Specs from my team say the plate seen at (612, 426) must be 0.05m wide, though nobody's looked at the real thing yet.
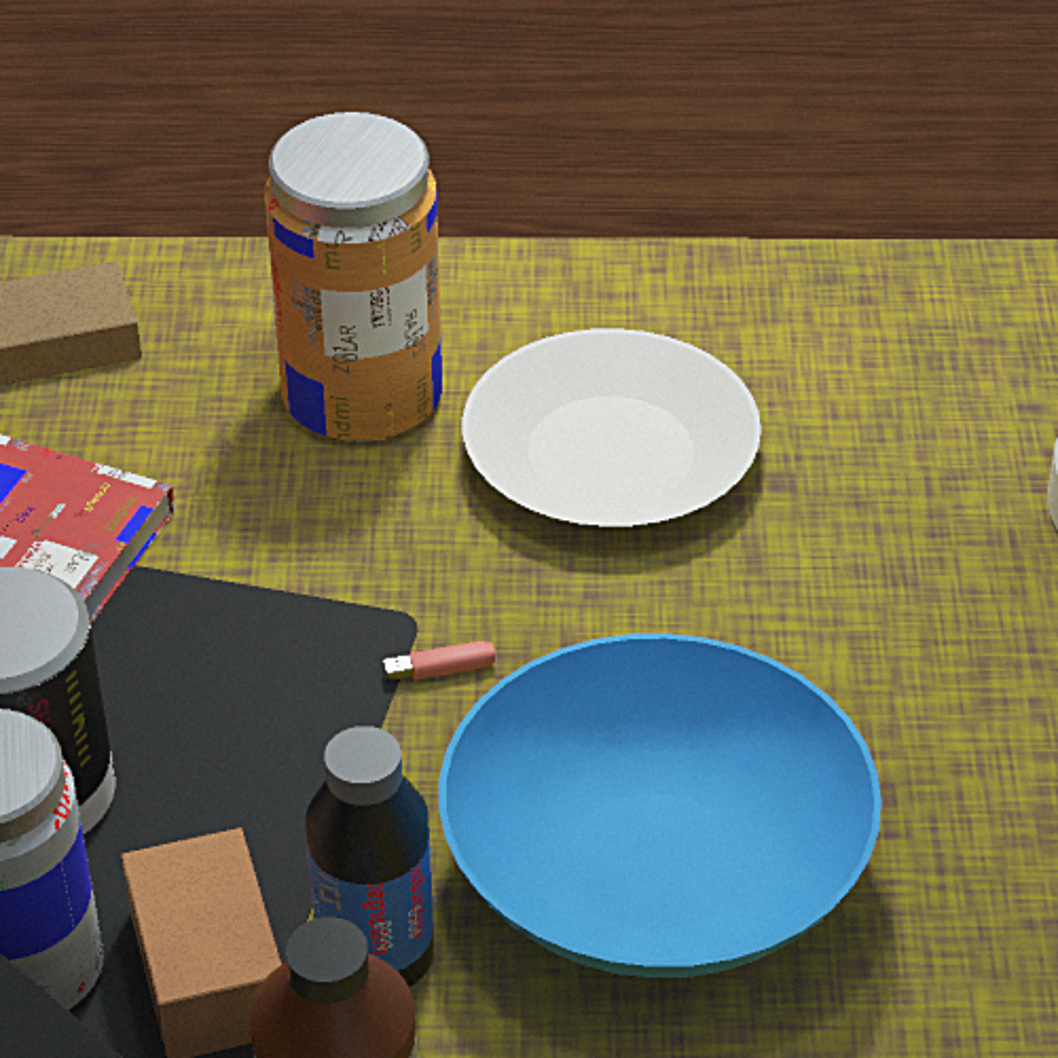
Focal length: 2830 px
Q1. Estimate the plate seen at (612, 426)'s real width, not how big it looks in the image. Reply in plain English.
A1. About 0.15m across.

